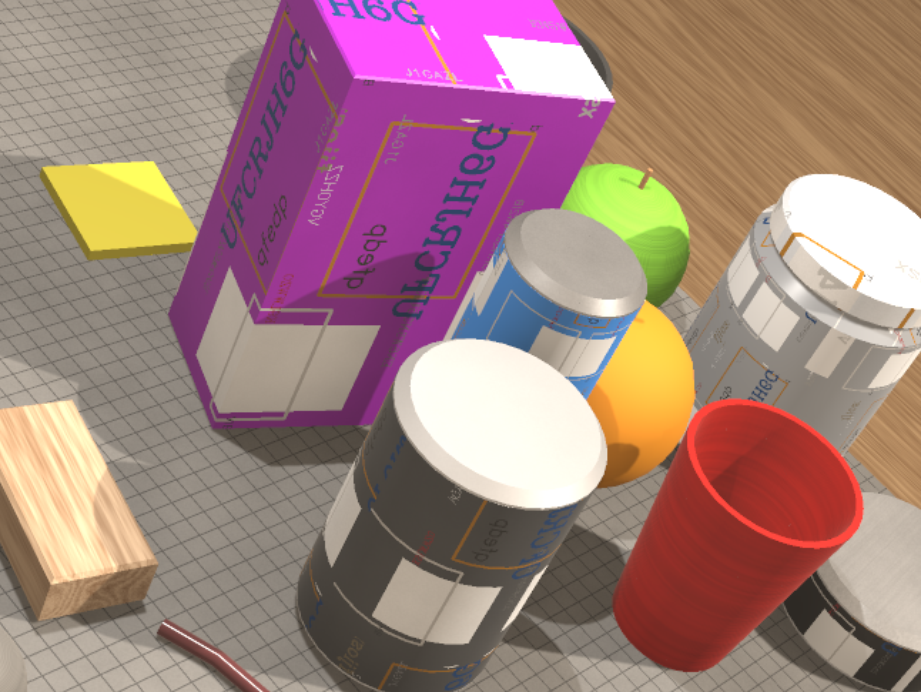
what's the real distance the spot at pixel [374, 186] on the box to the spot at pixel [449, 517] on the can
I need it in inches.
approx. 4.9 in
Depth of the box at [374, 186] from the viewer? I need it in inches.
approx. 24.3 in
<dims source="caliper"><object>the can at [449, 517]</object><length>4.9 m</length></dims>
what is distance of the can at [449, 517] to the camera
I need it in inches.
approx. 22.3 in
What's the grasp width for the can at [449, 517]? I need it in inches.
approx. 2.8 in
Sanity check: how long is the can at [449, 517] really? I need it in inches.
That 4.9 m doesn't fit this picture. I'd estimate 4.9 in.
